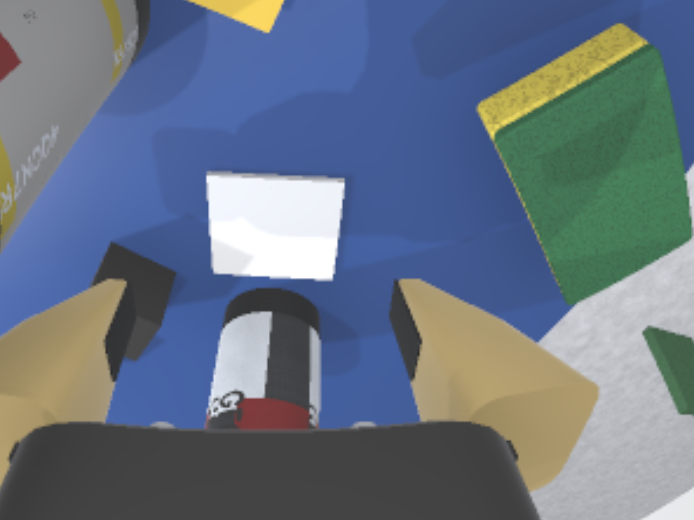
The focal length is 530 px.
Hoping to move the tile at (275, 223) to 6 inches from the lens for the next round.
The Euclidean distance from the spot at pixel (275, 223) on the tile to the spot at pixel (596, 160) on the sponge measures 5 inches.
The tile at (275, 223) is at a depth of 8 inches.
